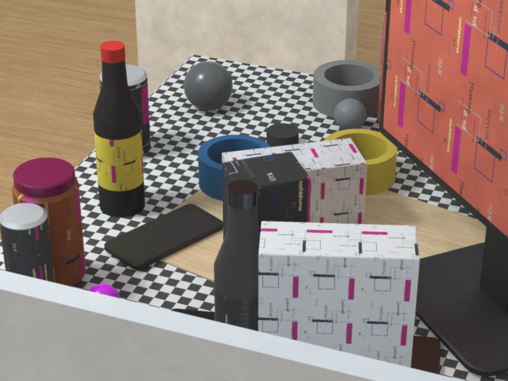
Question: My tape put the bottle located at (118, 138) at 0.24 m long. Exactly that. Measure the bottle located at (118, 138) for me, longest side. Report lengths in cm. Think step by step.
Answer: Real size = 24.0 cm (given)
There's nothing to calculate: the length is 24.0 cm.
